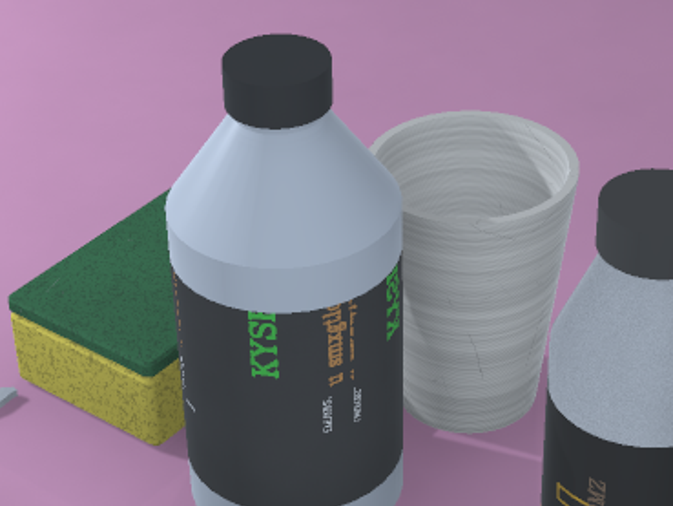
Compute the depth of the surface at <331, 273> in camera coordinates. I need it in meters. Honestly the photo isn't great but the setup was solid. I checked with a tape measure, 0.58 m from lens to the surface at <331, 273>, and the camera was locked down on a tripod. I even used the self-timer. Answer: 0.58 m
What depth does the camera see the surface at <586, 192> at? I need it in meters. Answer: 0.828 m
